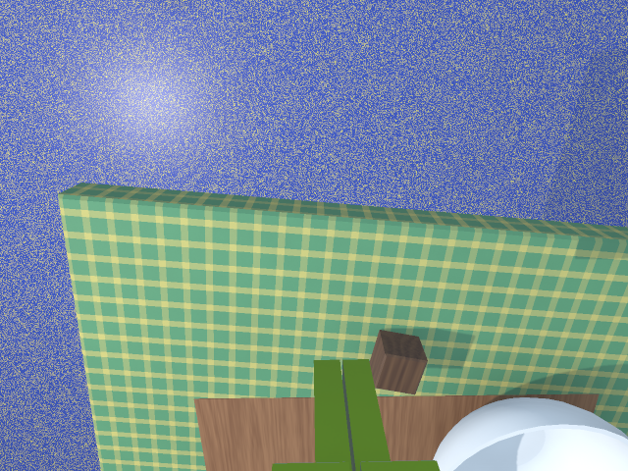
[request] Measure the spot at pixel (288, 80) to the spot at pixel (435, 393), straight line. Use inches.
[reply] ~28.9 inches
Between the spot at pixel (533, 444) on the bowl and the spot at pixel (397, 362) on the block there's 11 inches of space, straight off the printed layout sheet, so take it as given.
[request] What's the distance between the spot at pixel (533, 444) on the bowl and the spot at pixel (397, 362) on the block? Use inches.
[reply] 11 inches
